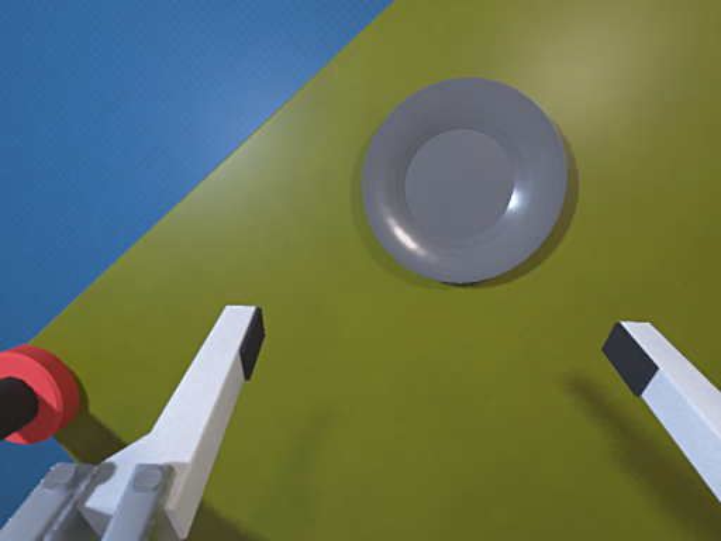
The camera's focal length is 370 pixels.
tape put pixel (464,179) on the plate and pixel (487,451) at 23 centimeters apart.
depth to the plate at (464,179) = 28.1 centimeters
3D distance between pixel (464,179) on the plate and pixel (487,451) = 23 centimeters
